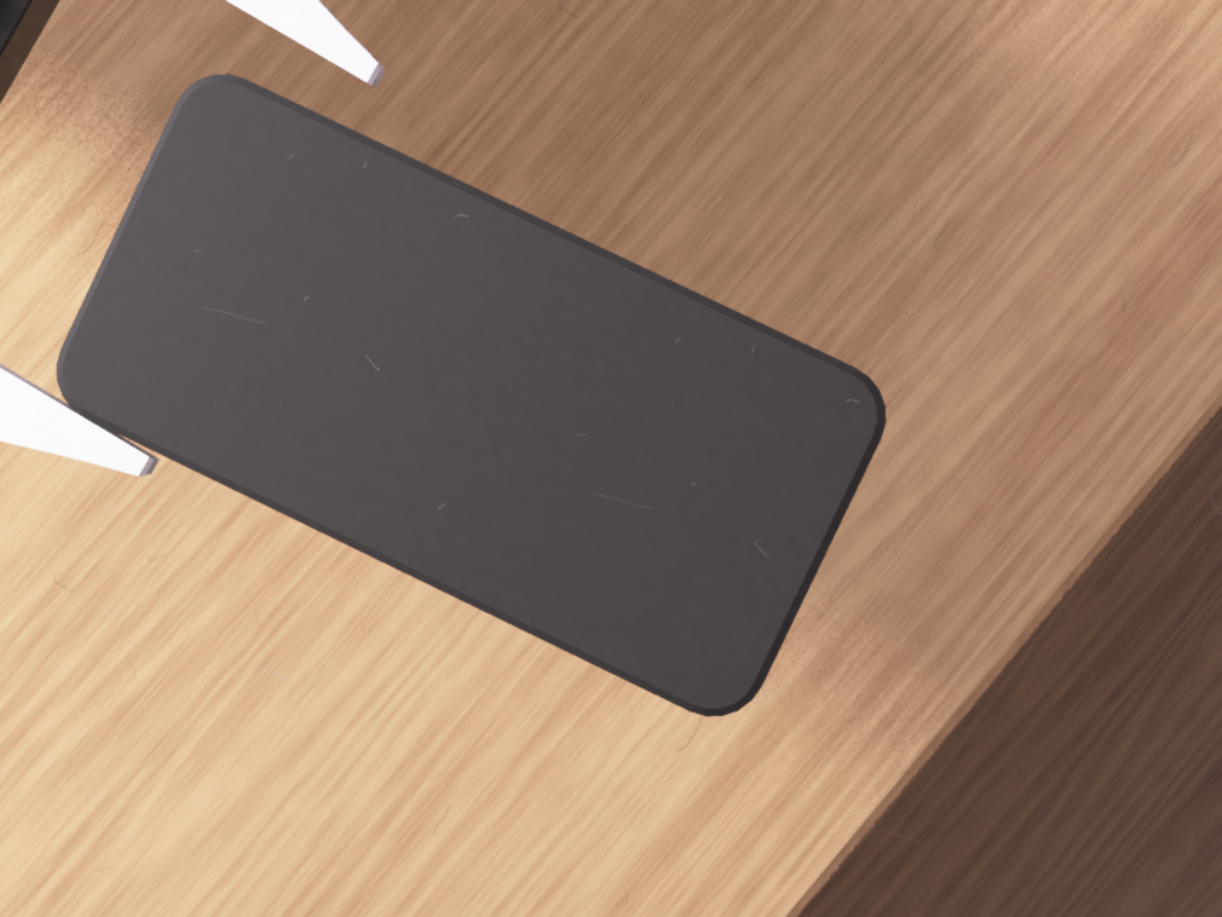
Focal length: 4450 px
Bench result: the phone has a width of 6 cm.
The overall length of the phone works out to 12.4 cm.
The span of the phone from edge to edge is 6 cm.
